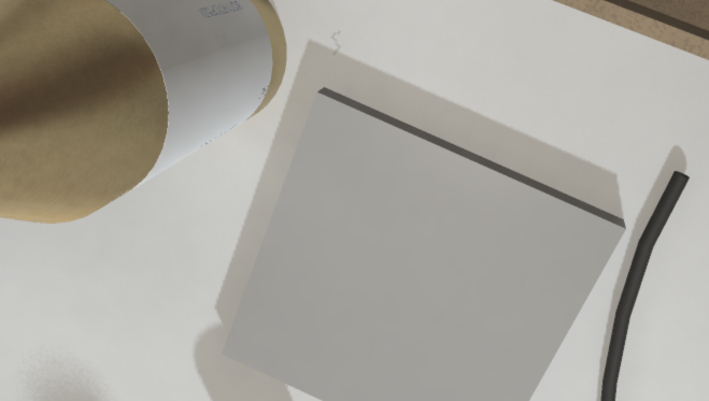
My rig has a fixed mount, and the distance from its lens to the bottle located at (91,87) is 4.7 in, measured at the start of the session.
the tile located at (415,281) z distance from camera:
7.9 in
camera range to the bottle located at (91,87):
4.7 in
